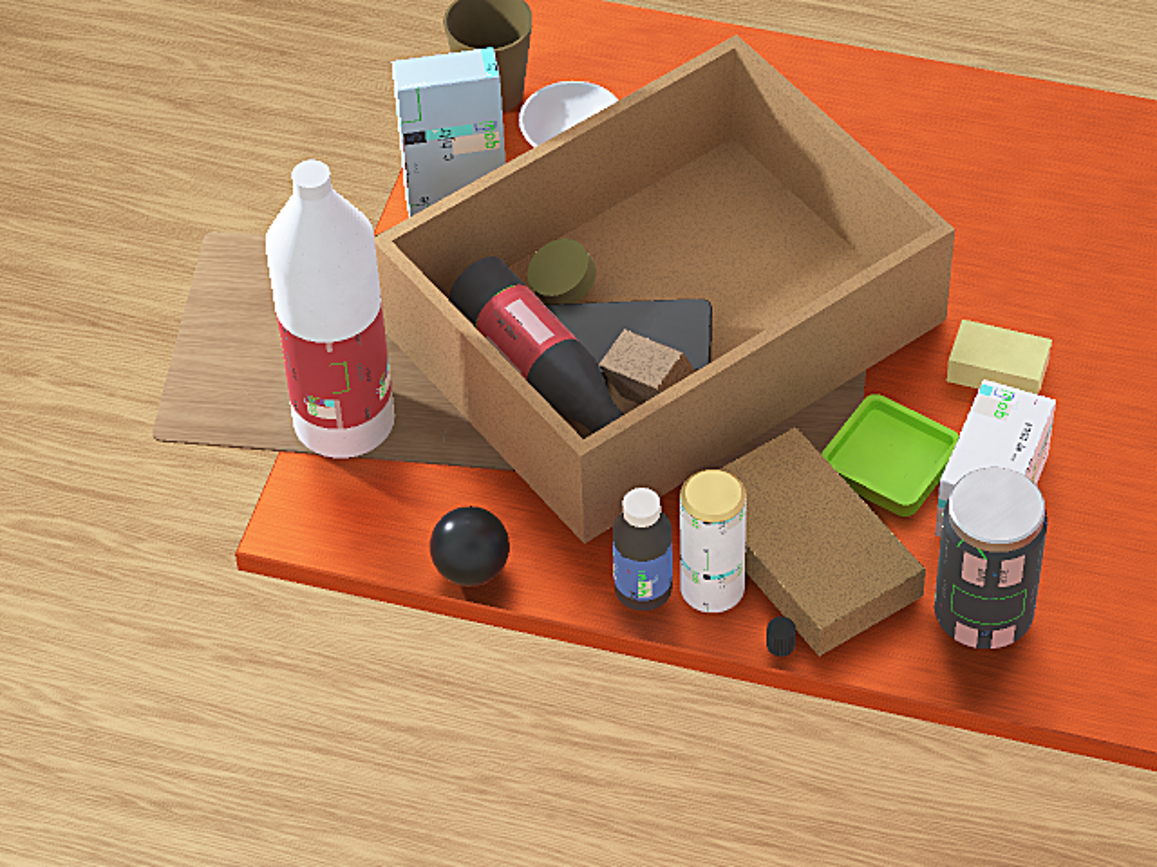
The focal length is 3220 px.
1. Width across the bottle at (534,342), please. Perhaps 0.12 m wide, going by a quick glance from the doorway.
~0.05 m
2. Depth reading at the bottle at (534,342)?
~2.75 m
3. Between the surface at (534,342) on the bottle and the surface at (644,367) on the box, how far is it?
~0.1 m
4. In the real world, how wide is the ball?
~0.06 m
